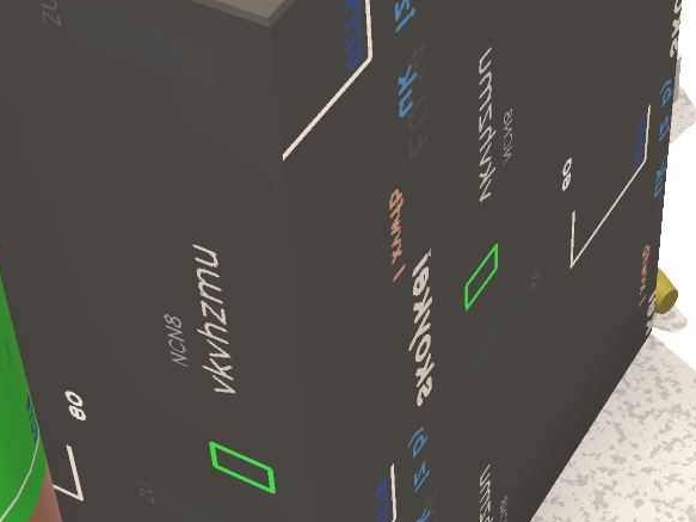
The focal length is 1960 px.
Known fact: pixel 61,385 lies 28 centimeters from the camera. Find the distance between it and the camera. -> Depth: 28 centimeters.
